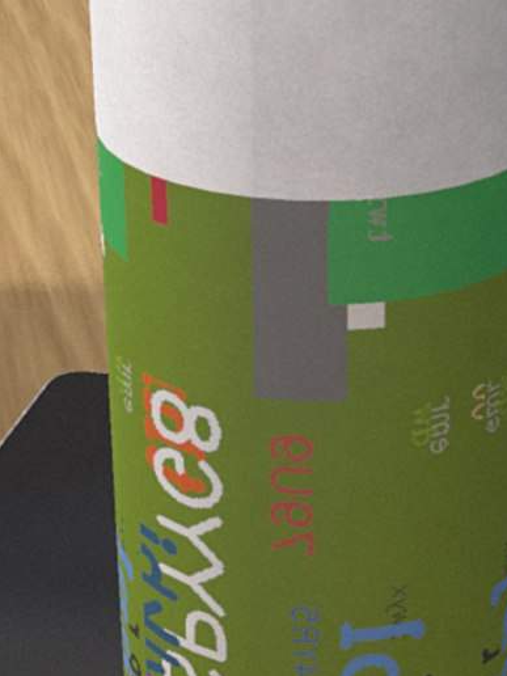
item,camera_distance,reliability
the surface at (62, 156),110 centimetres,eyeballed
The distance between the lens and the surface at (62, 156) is 76.9 centimetres.
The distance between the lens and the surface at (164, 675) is 37.4 centimetres.
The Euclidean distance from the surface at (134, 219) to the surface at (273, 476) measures 4.7 centimetres.
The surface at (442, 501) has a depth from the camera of 34.9 centimetres.
